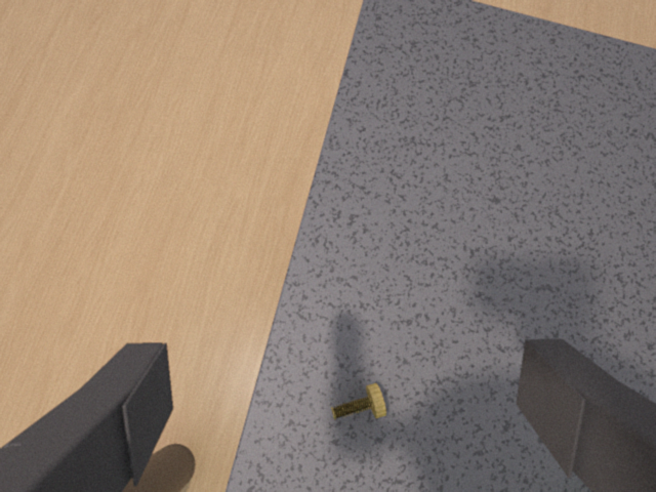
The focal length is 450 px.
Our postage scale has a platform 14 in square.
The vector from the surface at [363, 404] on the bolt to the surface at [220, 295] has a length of 27.5 in.
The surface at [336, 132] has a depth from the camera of 19 in.
